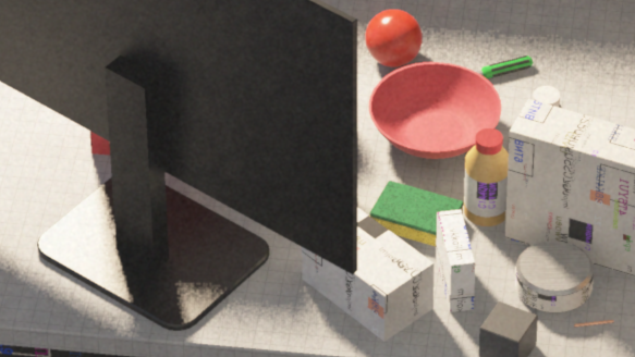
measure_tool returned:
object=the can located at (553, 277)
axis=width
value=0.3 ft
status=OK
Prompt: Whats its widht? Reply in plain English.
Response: 0.3 ft

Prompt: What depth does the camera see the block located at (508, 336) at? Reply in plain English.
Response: 13.8 ft.

